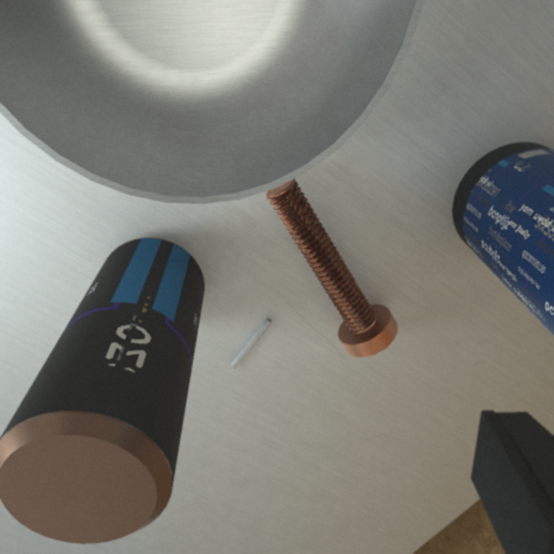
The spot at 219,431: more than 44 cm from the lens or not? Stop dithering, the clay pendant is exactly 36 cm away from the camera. No
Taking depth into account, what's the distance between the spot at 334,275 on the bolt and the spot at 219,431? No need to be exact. 14 cm
